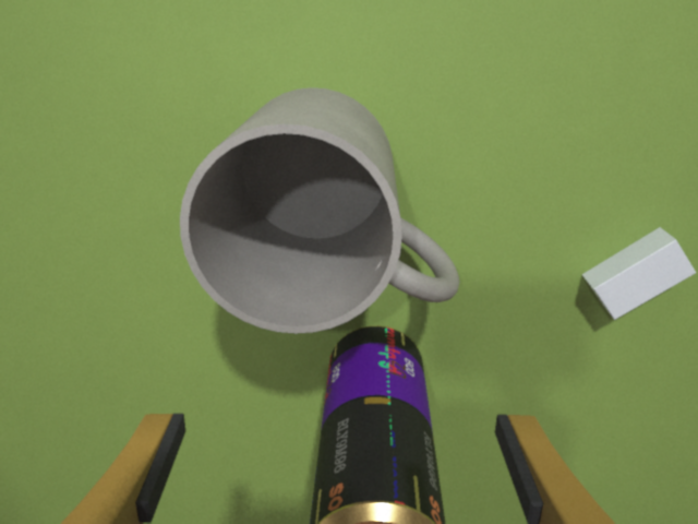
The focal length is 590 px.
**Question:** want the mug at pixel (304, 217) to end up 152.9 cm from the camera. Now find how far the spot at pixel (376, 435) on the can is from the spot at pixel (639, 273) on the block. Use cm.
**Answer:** Approx. 15.5 cm.

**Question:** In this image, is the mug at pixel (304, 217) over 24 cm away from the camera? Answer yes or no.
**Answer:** Yes.

